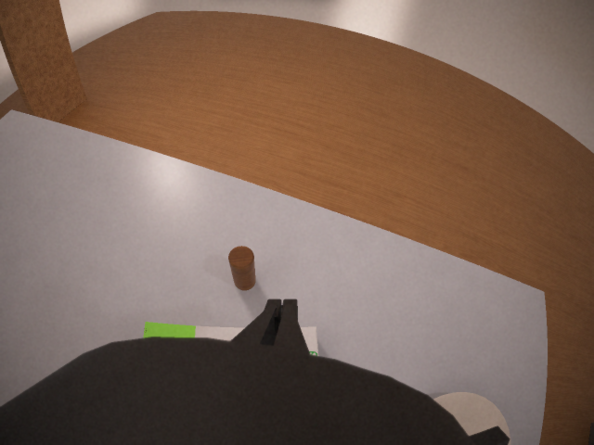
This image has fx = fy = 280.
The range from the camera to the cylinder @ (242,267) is 22.4 cm.
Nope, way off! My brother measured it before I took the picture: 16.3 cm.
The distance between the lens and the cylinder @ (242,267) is 16.3 cm.
